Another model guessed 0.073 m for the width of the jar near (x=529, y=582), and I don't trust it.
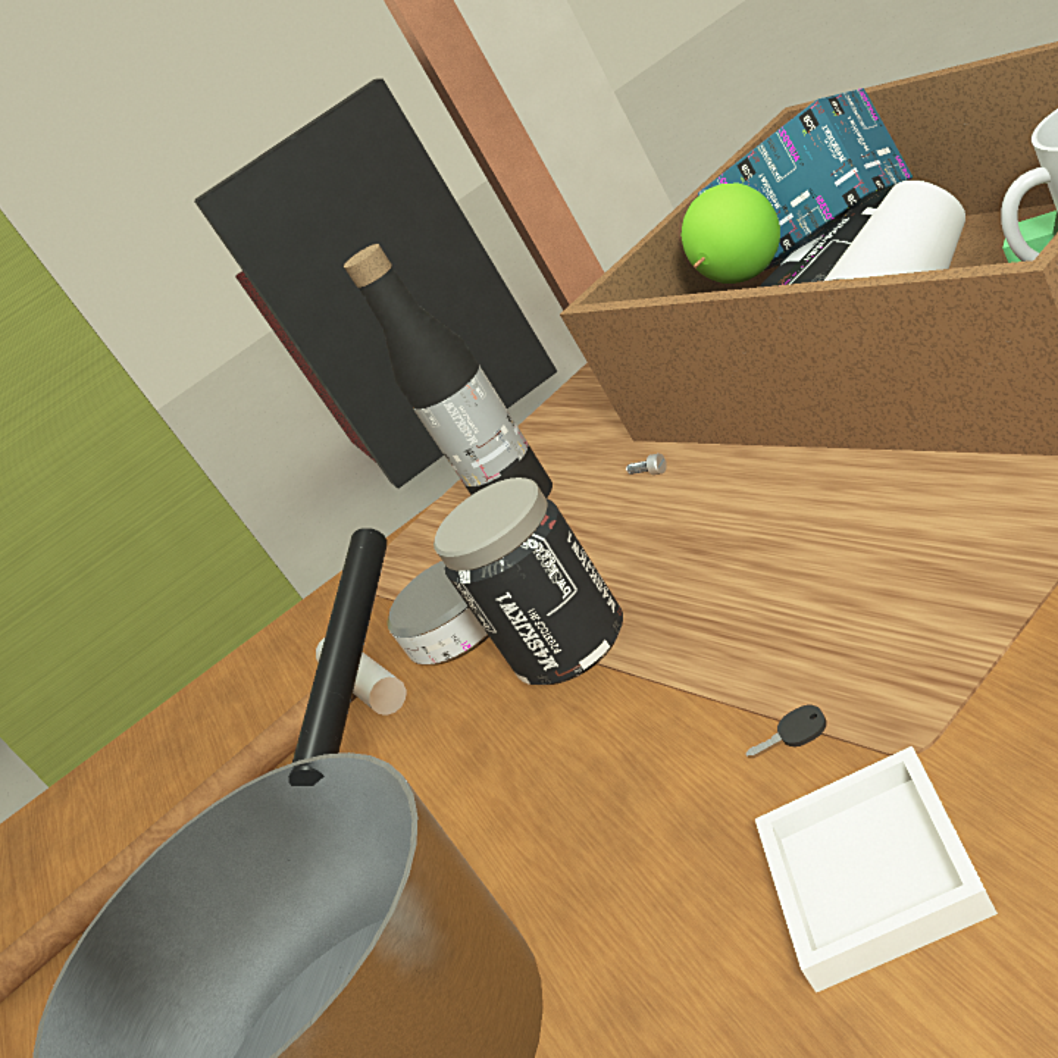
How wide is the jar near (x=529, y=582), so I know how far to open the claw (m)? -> 0.077 m
